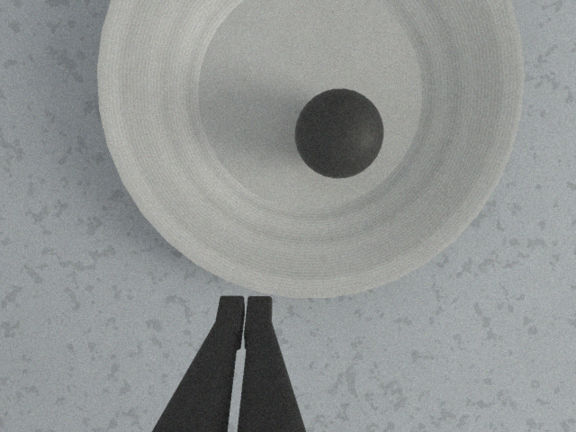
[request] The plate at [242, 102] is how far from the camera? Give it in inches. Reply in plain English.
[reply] Estimated at 8 inches.
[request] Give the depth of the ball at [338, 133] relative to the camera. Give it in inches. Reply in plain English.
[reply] It's roughly 7 inches from the lens.
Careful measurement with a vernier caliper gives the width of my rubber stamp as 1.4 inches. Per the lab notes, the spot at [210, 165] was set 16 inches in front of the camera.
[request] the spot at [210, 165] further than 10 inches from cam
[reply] yes
